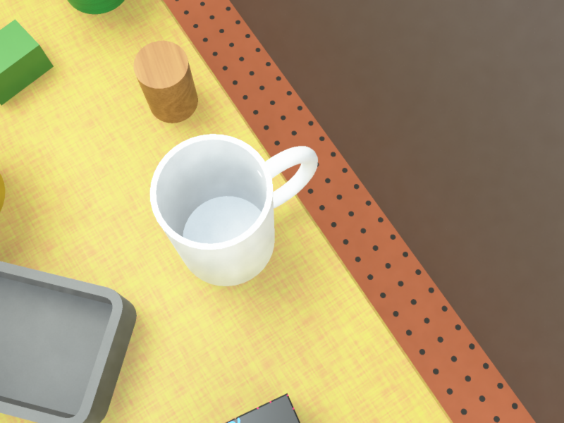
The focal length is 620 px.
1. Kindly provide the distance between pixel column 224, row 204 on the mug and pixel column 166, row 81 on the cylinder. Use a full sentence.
The vector from pixel column 224, row 204 on the mug to pixel column 166, row 81 on the cylinder has a length of 0.09 m.
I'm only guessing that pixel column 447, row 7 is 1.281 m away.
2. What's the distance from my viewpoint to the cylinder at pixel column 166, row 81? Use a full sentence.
In camera coordinates, the cylinder at pixel column 166, row 81 has a depth of 0.401 m.
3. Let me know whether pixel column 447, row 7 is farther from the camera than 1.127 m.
no
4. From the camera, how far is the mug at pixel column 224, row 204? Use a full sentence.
The camera is separated from the mug at pixel column 224, row 204 by 0.423 m.
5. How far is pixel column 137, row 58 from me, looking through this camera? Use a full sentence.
The camera sees pixel column 137, row 58 at a depth of 0.406 m.
